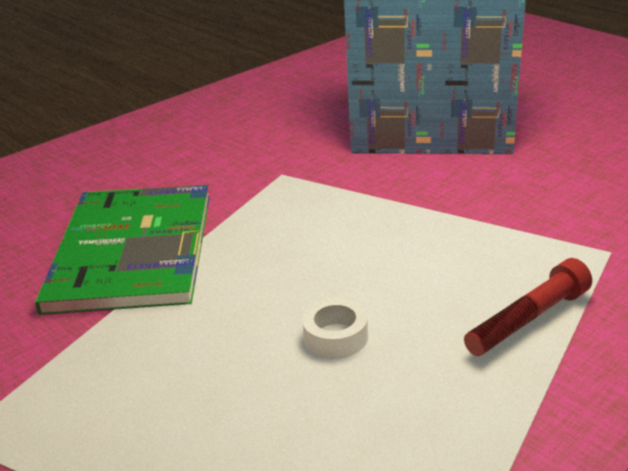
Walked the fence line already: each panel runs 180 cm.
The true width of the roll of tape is 4.7 cm.
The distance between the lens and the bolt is 61.6 cm.
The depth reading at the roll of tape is 59.2 cm.
